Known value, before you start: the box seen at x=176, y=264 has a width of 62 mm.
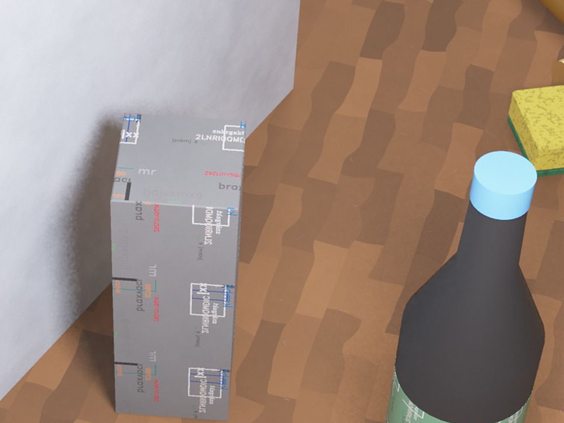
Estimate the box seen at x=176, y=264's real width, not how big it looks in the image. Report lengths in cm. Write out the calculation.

Real size ~ 6.2 cm (given)
There's nothing to calculate: the width is 6.2 cm.
